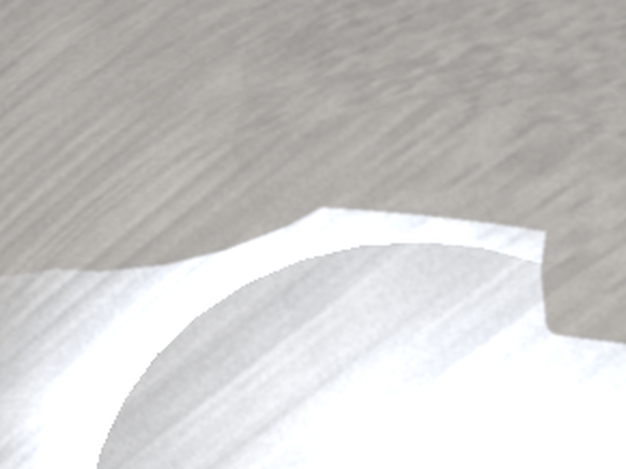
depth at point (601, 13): 14 cm
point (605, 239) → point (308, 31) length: 4 cm
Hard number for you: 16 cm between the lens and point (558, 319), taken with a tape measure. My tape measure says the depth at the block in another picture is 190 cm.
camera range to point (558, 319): 16 cm
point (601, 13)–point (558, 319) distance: 3 cm
